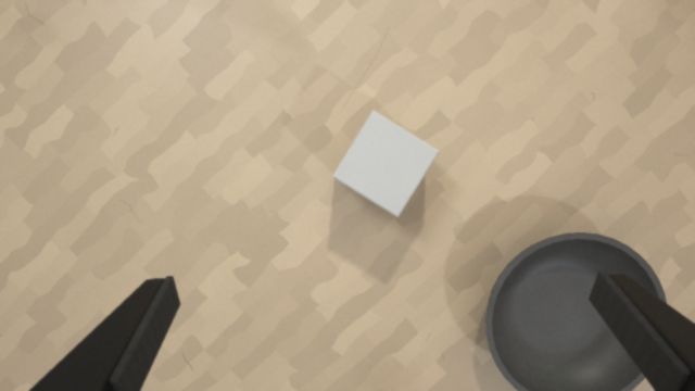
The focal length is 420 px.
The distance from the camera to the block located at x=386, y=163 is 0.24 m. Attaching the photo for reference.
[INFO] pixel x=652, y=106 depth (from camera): 0.28 m.
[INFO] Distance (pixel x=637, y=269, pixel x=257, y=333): 0.252 m.
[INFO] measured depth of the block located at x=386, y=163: 0.24 m.
